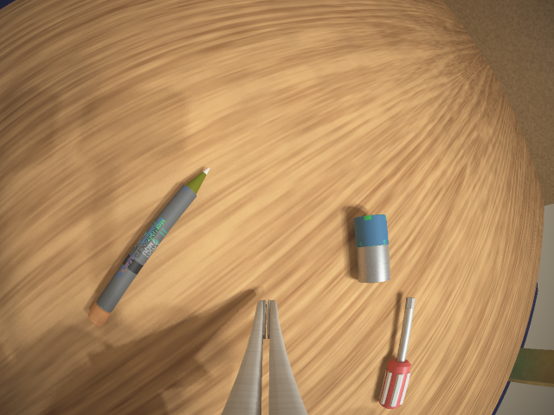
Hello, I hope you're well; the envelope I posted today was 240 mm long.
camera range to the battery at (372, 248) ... 175 mm
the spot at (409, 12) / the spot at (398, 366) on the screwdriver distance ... 604 mm
